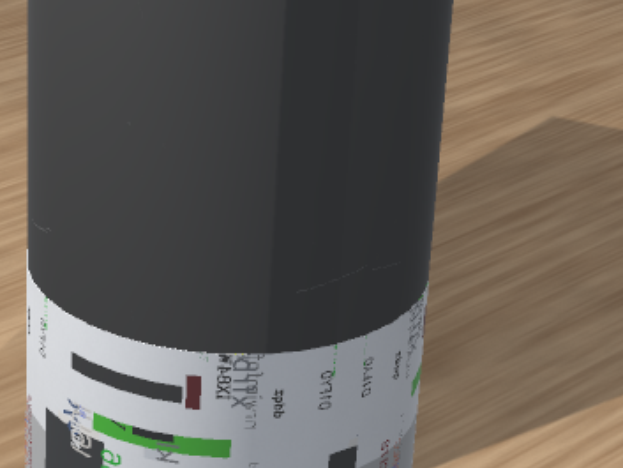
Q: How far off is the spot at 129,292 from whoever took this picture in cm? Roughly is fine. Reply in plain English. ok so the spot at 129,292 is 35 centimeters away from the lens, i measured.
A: Relative to the camera, the spot at 129,292 sits at a depth of 35 centimeters.
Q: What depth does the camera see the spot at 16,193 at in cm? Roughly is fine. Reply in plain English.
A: The depth of the spot at 16,193 is 70 centimeters.
